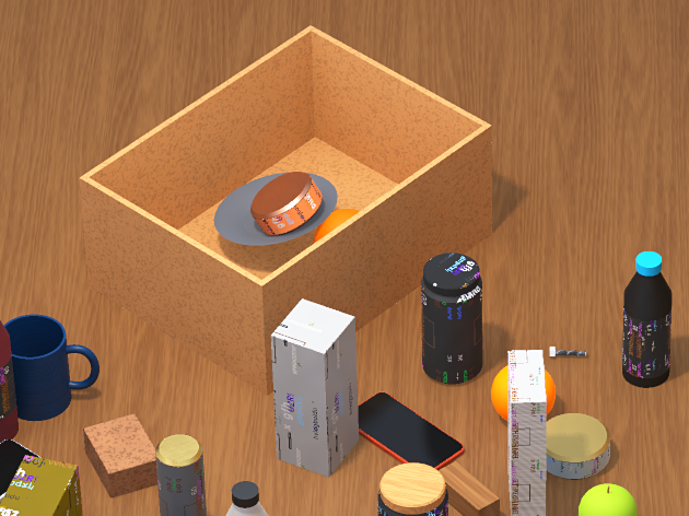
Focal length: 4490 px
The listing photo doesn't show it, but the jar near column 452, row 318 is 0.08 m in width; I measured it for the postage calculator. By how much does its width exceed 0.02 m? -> 0.06 m.
